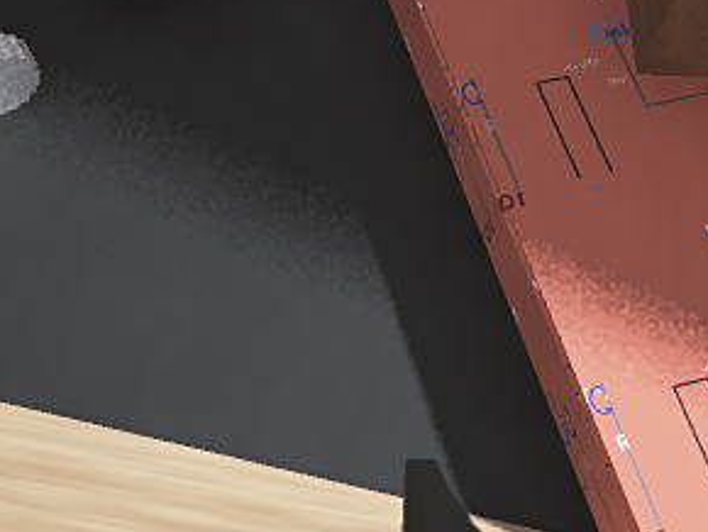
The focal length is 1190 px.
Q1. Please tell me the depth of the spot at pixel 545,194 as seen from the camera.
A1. 254 mm.

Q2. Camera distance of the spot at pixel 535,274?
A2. 245 mm.

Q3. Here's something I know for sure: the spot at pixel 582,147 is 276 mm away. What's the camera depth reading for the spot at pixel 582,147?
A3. 276 mm.

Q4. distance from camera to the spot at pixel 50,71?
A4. 293 mm.

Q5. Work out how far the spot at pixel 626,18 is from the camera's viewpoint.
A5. 295 mm.

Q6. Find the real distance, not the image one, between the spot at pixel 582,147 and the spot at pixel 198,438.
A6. 108 mm.

